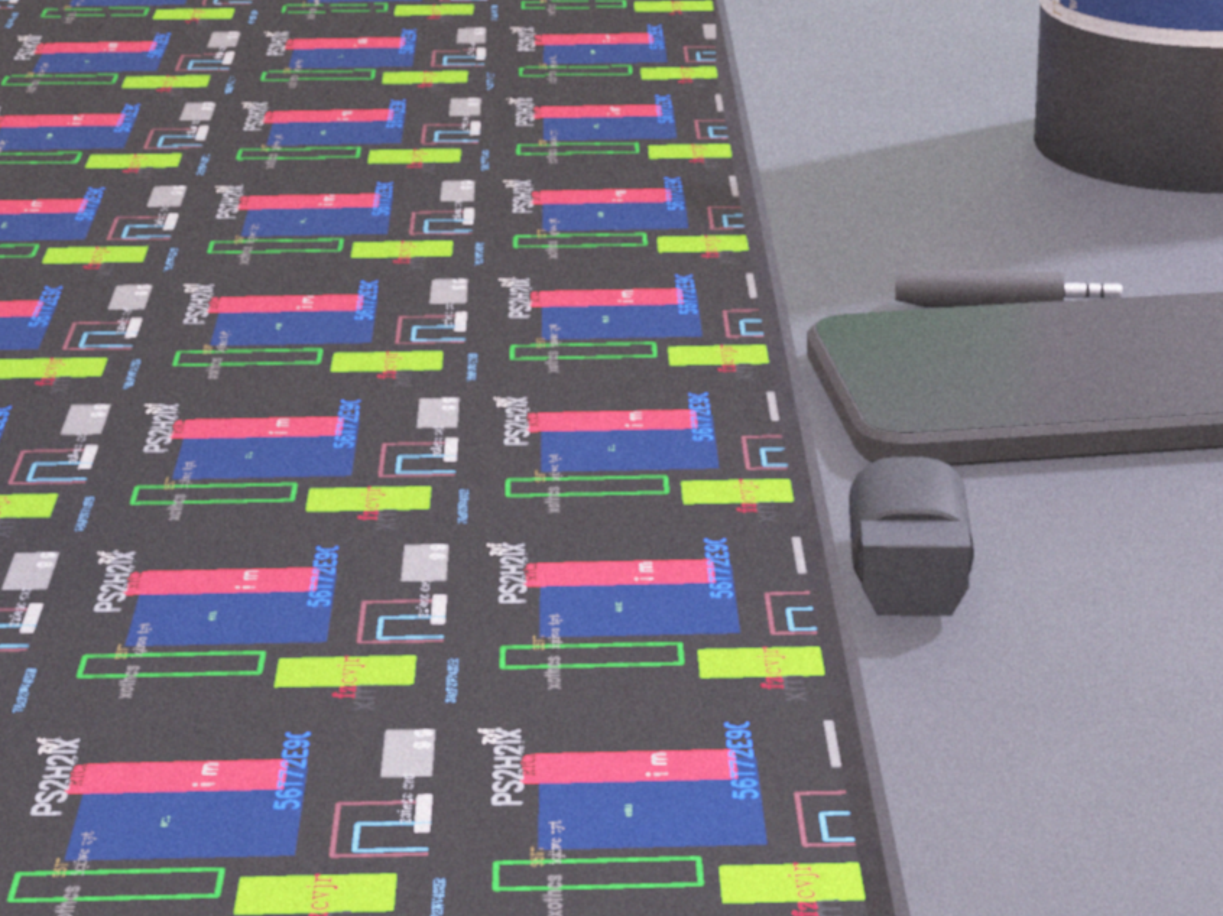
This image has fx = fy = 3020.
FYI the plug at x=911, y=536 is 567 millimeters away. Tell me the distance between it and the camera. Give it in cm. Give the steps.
Depth = 56.7 cm (as stated)
No estimate is needed, so the answer is 56.7 cm.
